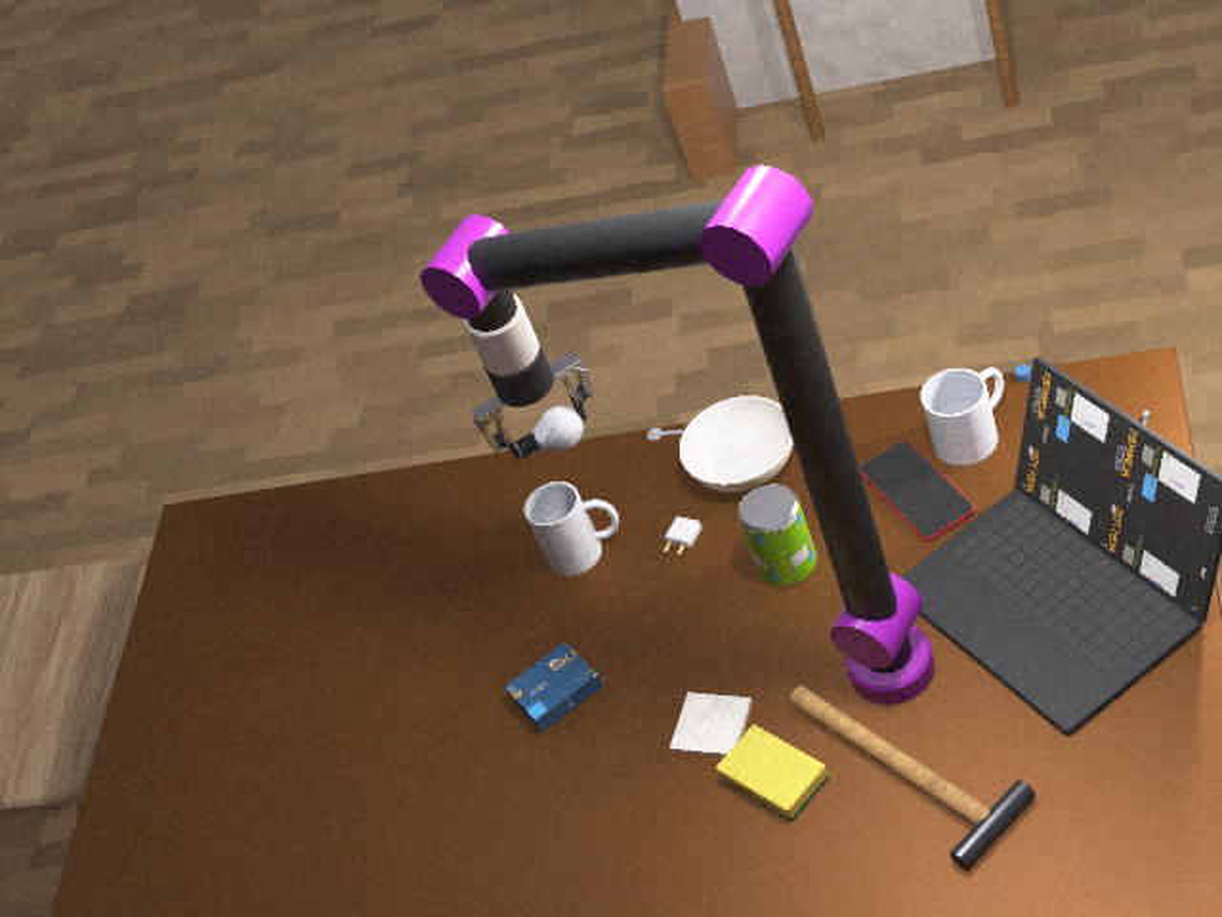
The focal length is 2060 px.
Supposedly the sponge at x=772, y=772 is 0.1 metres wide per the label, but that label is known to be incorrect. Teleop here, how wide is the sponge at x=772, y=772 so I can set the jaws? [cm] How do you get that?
Depth ≈ 227.8 cm
Endpoints: (756, 799), (789, 745)
Span in the image = √((789 − 756)² + (799 − 745)²) = 63 px
Actual span = depth × span in the image ÷ focal length = 227.8 × 63 ÷ 2060 = 7.0 cm
